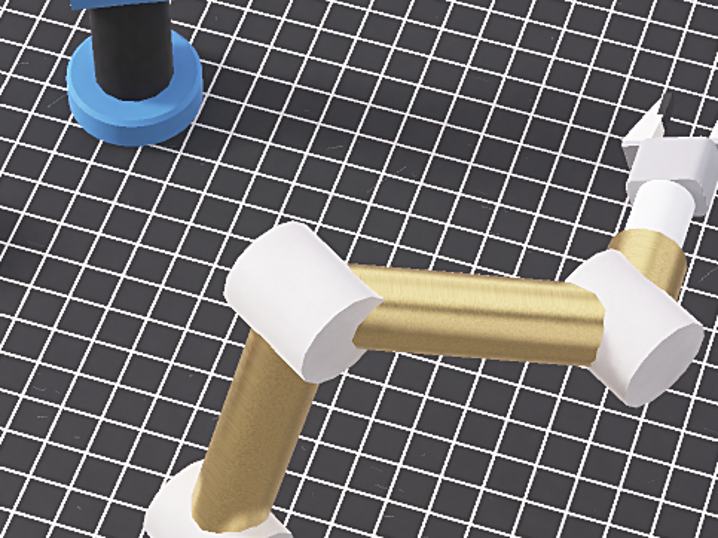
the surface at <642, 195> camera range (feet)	6.8
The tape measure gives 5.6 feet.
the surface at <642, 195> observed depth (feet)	5.6
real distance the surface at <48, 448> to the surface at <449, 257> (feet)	1
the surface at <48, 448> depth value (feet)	6.3
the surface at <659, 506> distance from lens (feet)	6.2
